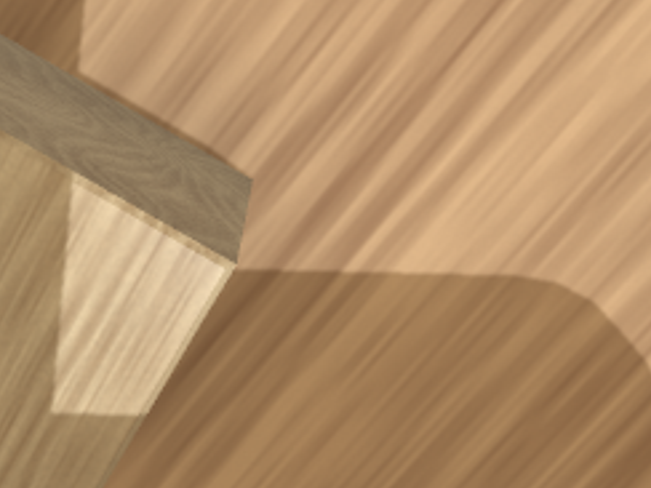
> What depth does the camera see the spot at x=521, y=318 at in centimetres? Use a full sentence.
The distance from the camera to the spot at x=521, y=318 is 20.8cm.
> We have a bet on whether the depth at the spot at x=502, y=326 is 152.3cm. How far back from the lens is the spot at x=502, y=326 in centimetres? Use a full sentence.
In camera coordinates, the spot at x=502, y=326 has a depth of 20.8cm.
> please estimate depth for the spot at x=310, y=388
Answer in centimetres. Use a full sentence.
Measured from the camera, the spot at x=310, y=388 is 21cm away.
